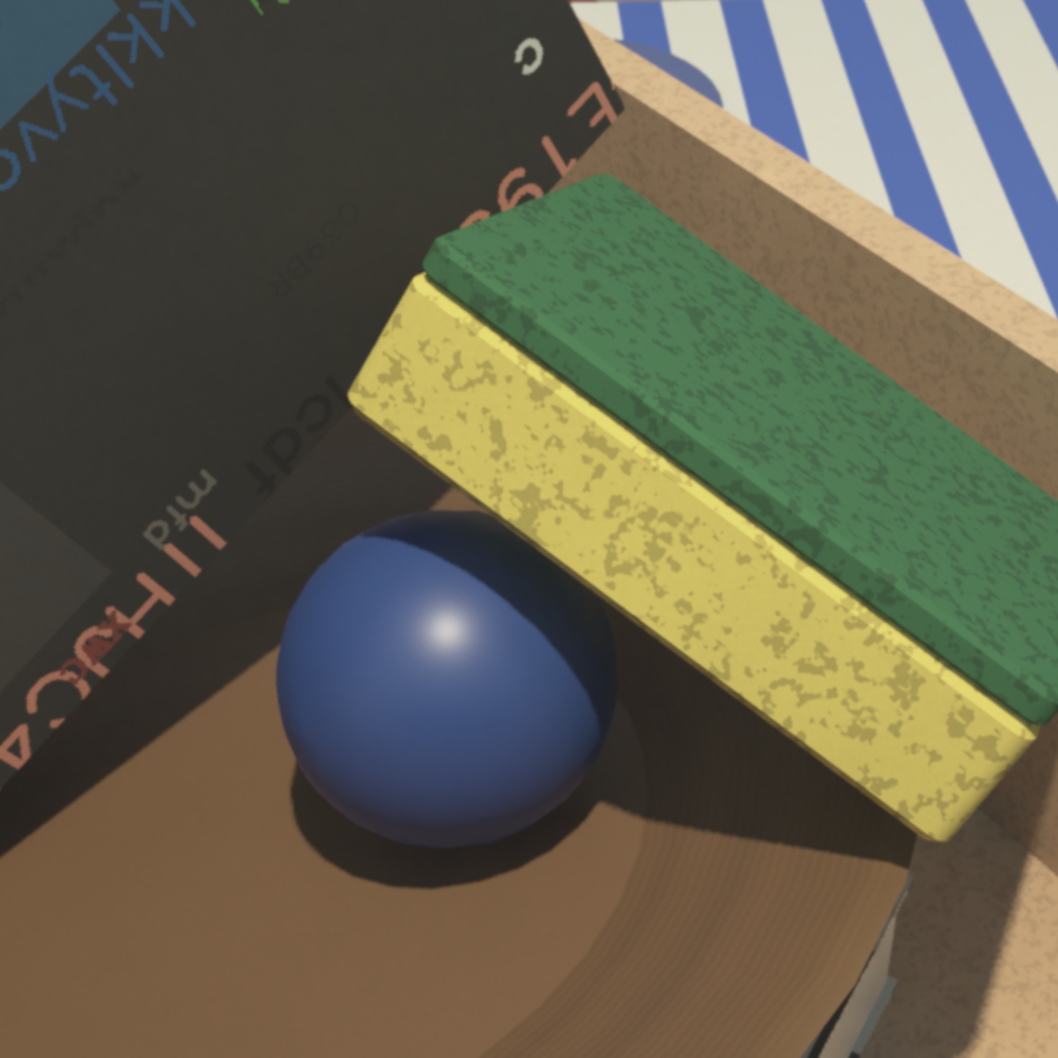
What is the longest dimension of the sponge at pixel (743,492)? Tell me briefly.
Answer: The longest visible dimension of the sponge at pixel (743,492) is 109 millimetres.
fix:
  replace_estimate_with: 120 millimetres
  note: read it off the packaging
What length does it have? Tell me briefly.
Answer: Along its longest axis, the sponge at pixel (743,492) measures 120 millimetres.
